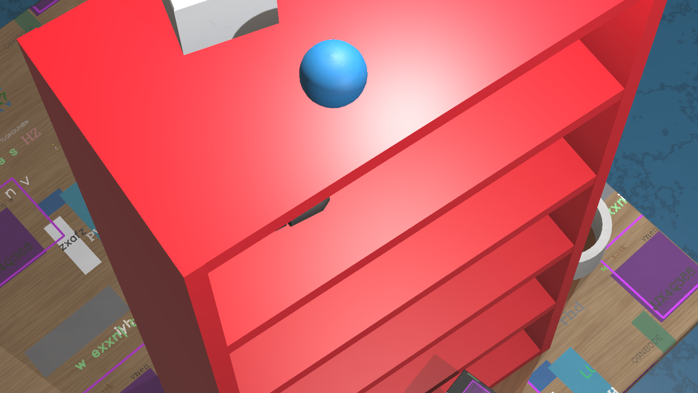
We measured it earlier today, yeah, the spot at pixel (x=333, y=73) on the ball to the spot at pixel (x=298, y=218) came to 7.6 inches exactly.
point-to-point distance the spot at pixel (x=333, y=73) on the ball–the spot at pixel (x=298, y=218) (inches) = 7.6
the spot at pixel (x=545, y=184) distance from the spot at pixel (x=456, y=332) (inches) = 13.1
